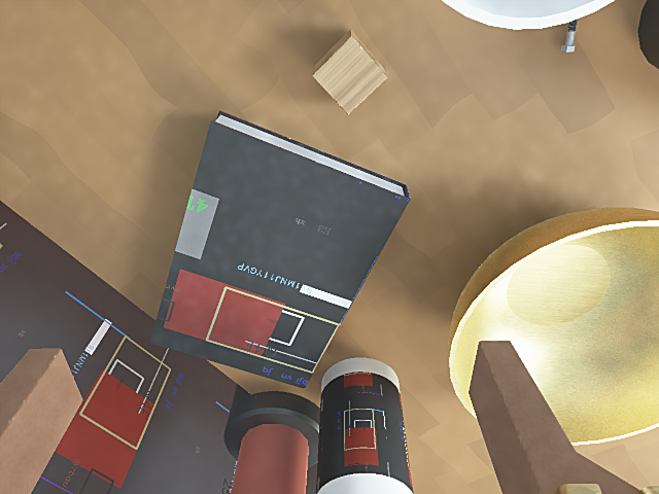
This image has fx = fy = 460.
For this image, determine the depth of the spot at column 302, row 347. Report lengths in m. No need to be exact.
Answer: 0.34
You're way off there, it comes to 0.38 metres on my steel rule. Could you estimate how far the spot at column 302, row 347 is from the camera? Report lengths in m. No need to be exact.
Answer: 0.38
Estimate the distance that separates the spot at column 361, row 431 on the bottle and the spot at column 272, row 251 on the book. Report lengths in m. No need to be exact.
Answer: 0.15
